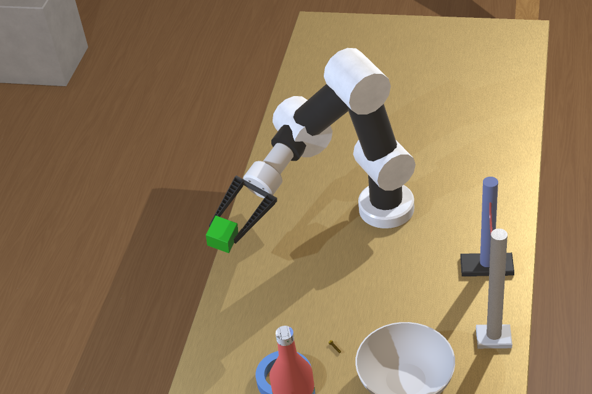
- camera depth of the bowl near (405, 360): 2.1m.
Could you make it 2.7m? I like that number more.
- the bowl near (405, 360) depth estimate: 2.1m.
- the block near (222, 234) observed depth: 2.2m.
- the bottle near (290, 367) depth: 1.8m.
